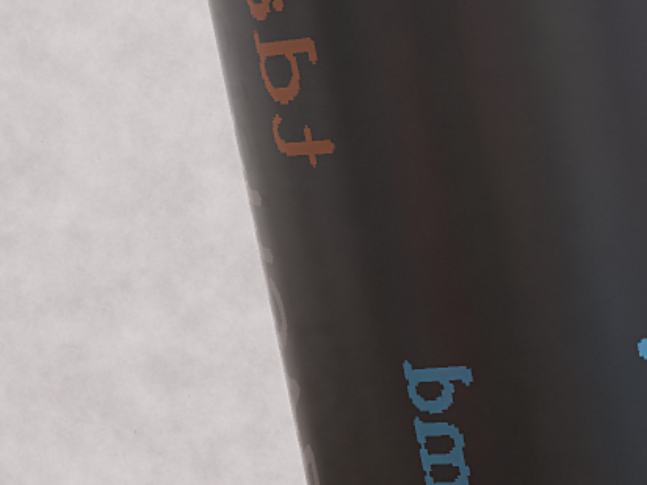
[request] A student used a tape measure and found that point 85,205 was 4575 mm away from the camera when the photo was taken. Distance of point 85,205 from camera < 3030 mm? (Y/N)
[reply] N
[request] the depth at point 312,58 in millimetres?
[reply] about 286 mm
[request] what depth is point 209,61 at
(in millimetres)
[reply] about 4472 mm
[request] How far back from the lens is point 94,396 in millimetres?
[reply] about 4643 mm
